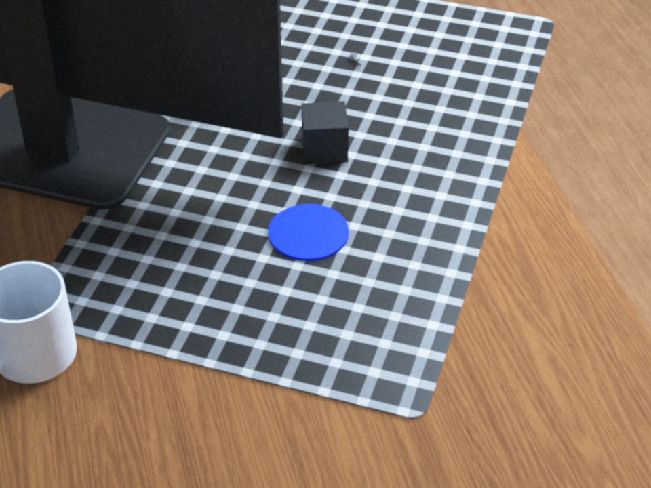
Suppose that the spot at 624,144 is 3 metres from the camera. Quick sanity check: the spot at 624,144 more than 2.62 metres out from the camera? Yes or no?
Yes.
